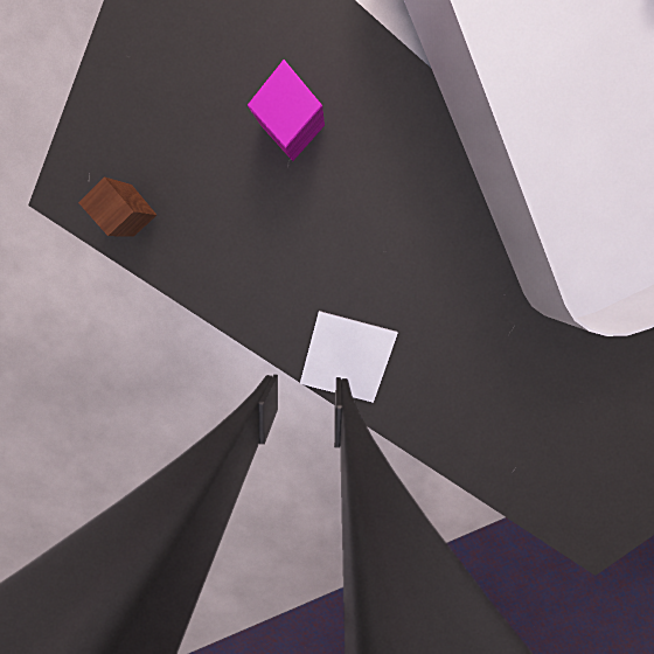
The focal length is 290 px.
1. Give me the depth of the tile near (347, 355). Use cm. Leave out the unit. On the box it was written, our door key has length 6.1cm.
23.8
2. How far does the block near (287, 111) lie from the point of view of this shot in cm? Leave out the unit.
16.7
